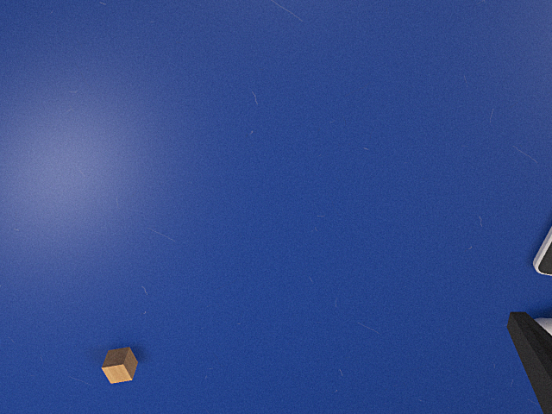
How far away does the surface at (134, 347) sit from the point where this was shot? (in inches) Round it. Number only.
21
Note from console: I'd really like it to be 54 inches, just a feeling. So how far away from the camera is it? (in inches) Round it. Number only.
21
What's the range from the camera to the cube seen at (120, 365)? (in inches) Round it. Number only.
20
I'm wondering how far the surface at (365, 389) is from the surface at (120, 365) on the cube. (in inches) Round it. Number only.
10
